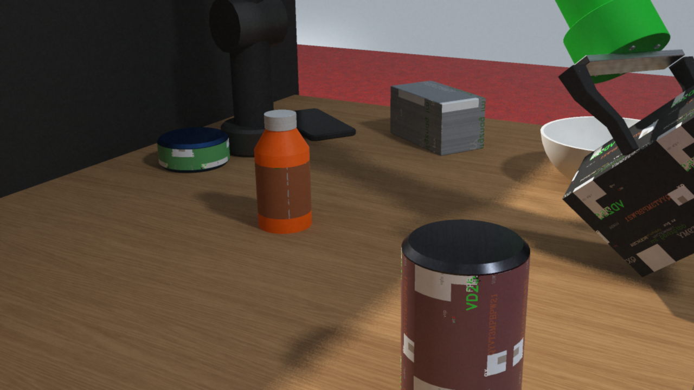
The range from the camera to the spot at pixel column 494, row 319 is 17.5 inches.
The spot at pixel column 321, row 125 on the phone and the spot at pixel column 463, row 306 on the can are 27.1 inches apart.
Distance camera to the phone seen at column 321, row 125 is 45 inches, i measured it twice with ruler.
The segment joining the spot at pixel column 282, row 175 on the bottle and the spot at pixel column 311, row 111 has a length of 18.3 inches.
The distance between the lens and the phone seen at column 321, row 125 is 45 inches.
